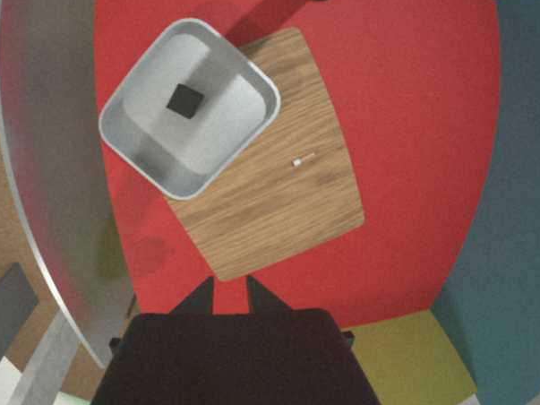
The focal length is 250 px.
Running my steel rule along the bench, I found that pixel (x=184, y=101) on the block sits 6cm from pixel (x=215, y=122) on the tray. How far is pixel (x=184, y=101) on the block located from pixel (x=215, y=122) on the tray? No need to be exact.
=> 6cm.
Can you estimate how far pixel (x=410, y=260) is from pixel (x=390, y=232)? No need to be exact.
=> Approx. 12cm.
